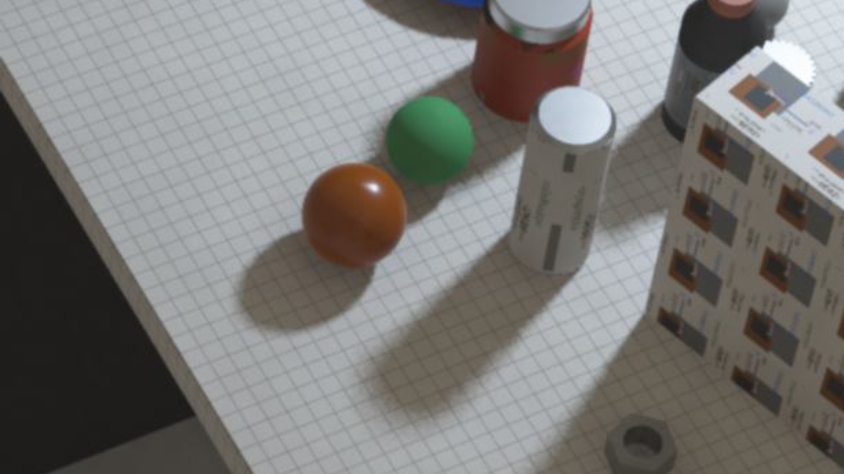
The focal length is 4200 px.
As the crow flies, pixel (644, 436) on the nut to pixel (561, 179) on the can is 17 centimeters.
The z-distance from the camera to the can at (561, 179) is 260 centimeters.
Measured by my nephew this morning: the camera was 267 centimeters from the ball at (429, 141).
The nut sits 260 centimeters from the camera.
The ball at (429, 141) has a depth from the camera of 267 centimeters.
